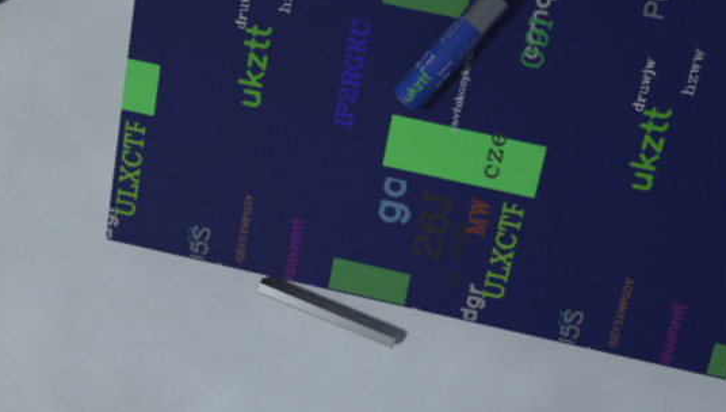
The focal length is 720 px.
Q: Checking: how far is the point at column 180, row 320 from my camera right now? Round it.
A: Approximately 28 cm.
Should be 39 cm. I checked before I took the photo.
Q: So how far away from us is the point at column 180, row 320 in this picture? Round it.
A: 39 cm.
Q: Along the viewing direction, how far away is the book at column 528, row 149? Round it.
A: Approximately 33 cm.
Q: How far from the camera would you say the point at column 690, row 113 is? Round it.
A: Approximately 31 cm.
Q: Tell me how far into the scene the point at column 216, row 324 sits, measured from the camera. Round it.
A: Approximately 39 cm.
